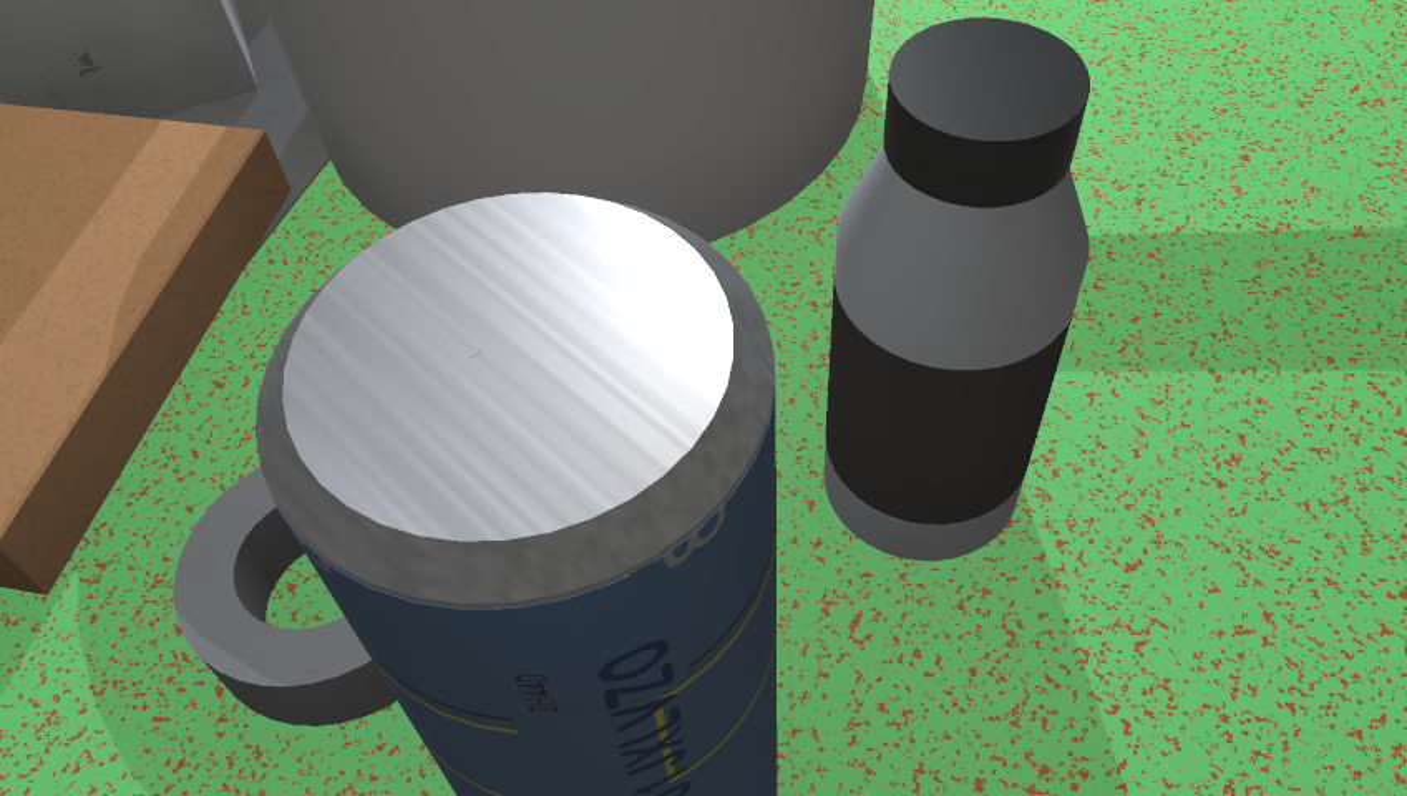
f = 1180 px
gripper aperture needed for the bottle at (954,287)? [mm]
~41mm
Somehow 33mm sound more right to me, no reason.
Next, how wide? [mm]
~41mm
